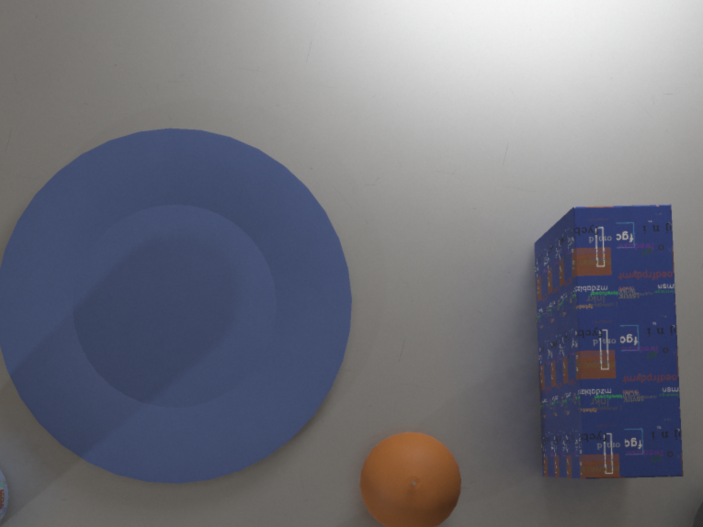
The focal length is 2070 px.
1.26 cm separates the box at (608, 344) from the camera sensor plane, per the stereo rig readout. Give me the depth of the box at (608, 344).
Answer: About 1.26 metres, going by the photo. Is 1.26 cm a typo?
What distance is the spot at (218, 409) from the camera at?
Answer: 1.45 metres
